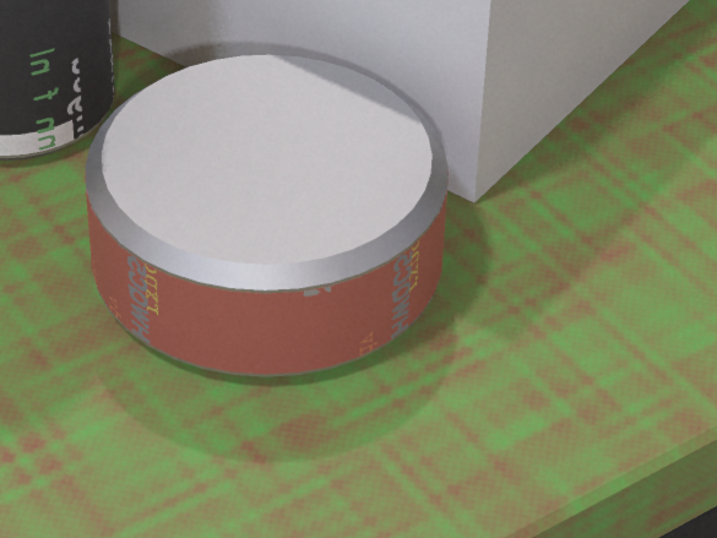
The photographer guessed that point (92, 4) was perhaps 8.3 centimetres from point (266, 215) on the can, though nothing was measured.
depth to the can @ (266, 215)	48.9 centimetres
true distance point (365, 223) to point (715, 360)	9 centimetres
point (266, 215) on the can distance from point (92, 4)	8.4 centimetres
